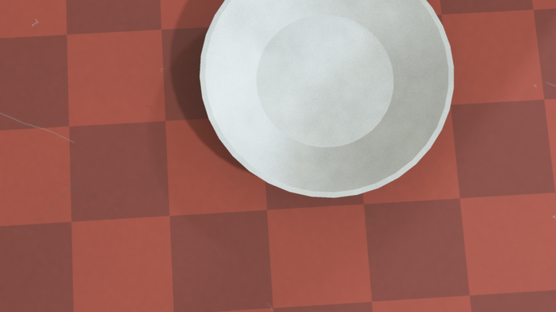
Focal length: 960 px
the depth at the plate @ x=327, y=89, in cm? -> 55.8 cm
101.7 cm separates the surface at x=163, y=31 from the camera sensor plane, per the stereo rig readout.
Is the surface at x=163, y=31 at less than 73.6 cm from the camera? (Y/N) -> N
